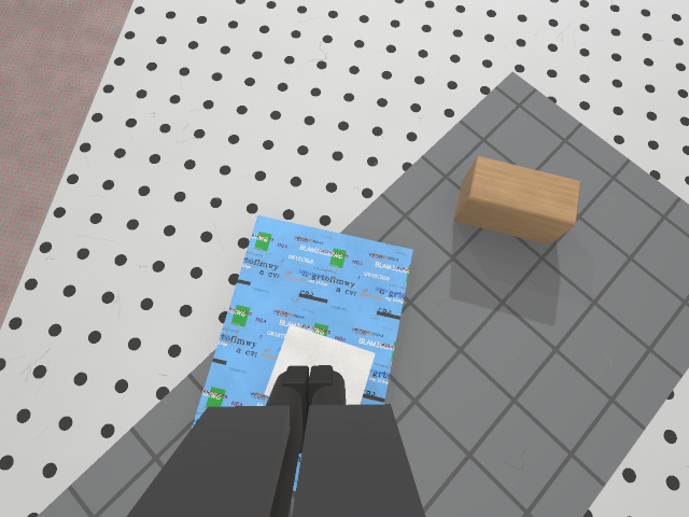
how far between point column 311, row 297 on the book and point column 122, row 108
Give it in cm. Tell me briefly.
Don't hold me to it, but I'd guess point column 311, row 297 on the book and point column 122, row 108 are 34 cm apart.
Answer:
Close to 24.8 cm.
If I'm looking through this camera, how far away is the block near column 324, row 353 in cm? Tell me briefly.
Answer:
Looks like 25.9 cm.
